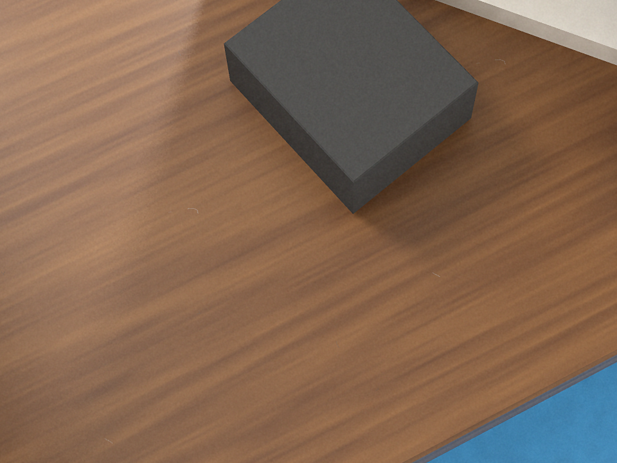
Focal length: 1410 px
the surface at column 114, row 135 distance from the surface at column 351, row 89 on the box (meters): 0.136
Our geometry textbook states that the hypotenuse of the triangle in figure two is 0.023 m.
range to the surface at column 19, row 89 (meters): 0.772
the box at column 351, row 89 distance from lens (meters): 0.717
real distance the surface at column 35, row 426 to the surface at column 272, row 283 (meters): 0.14
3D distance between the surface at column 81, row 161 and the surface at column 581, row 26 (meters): 0.279
